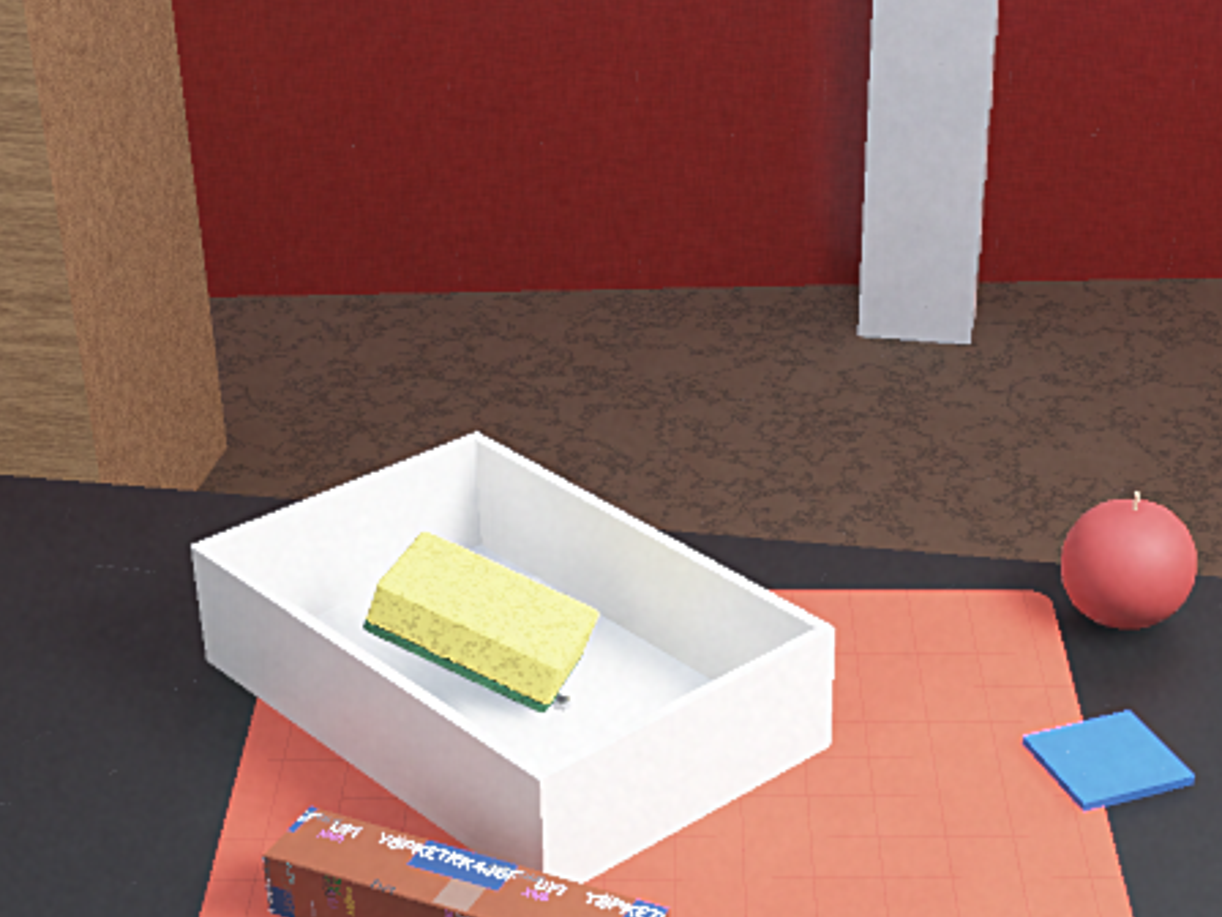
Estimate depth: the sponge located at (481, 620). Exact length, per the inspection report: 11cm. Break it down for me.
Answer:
Actual size ≈ 11.0 cm, as given
Endpoints: (386, 576), (576, 665)
Apparent size = √((576 − 386)² + (665 − 576)²) = 210 px
Focal length ≈ 2330 px
Depth = focal length × actual size / apparent size = 2330 × 11.0 / 210 = 122.0 cm
